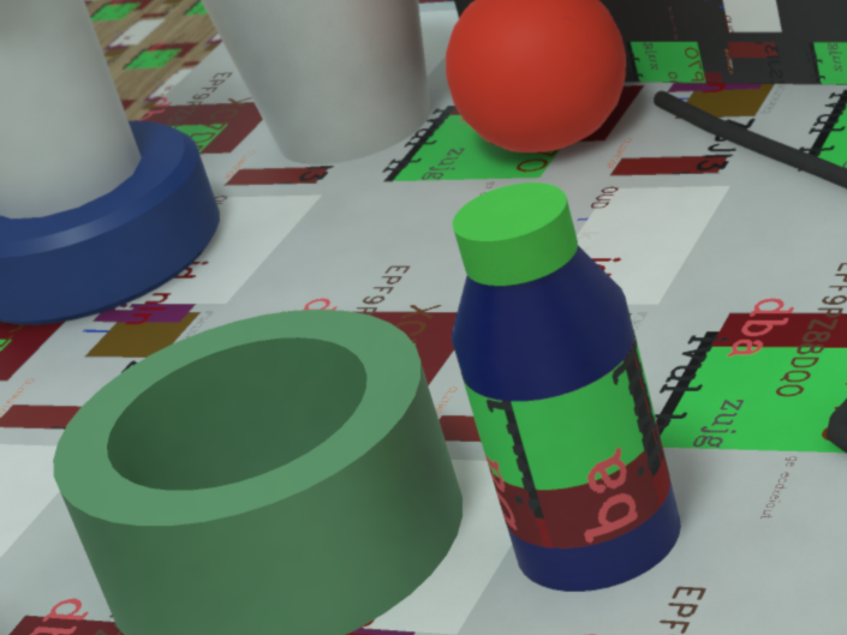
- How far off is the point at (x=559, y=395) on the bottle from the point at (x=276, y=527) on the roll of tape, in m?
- ~0.084 m
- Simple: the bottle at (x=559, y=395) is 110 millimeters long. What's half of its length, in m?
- 0.055 m
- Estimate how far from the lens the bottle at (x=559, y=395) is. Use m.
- ~0.554 m
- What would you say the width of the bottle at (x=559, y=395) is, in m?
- ~0.045 m
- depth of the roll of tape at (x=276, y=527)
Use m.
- ~0.572 m
